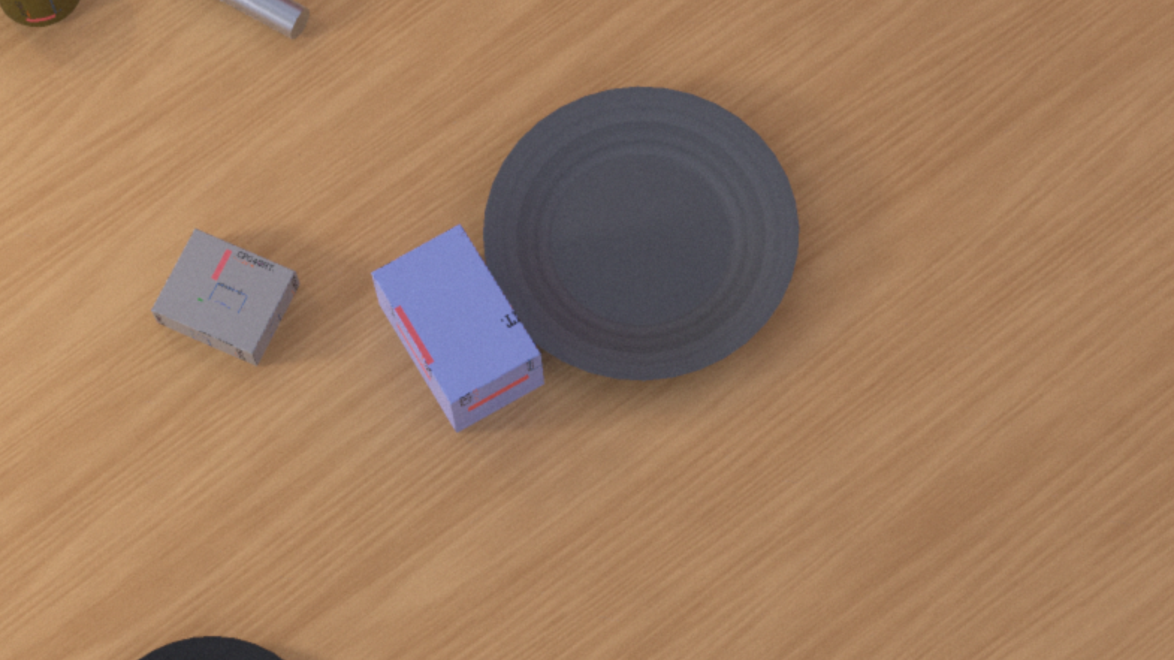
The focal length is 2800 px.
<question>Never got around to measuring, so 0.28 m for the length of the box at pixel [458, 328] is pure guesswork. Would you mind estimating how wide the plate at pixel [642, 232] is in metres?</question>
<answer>Approximately 0.23 m</answer>
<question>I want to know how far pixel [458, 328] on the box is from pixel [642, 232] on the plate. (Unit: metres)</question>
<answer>Approximately 0.18 m</answer>
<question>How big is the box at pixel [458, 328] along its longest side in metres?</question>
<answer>Approximately 0.13 m</answer>
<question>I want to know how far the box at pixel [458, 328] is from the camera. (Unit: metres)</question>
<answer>Approximately 2.03 m</answer>
